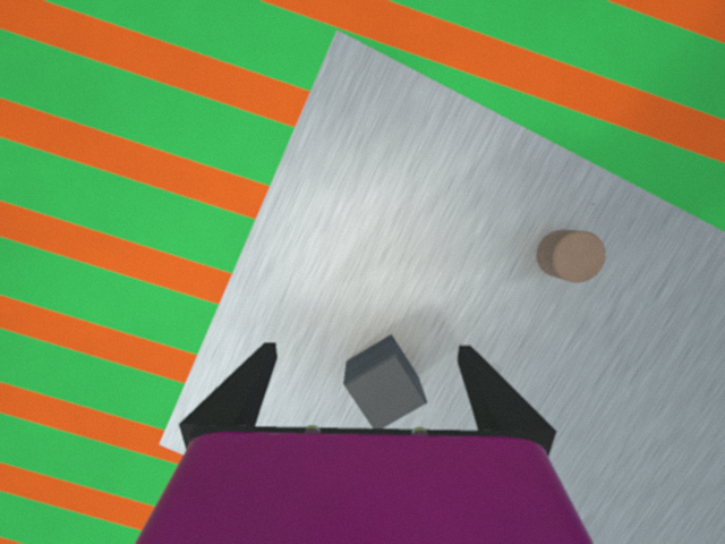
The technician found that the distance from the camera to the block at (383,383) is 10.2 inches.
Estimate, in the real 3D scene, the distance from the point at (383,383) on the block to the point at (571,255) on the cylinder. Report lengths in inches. 6.7 inches.
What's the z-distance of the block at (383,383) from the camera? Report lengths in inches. 10.2 inches.
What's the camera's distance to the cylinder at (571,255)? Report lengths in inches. 10.3 inches.
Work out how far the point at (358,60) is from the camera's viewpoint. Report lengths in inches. 10.6 inches.
